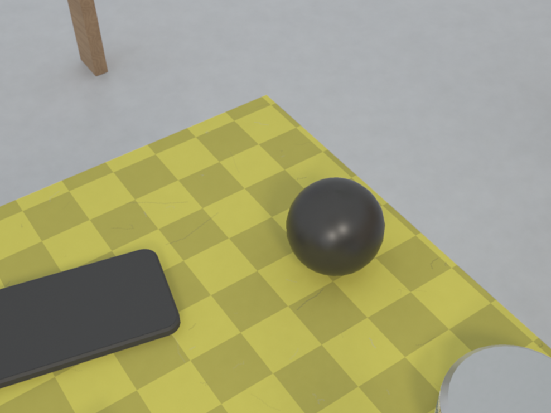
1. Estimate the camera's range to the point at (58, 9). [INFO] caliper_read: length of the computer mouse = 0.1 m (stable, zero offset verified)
Estimated at 2.27 m.
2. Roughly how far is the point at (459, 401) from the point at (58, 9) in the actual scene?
About 2.091 m apart.
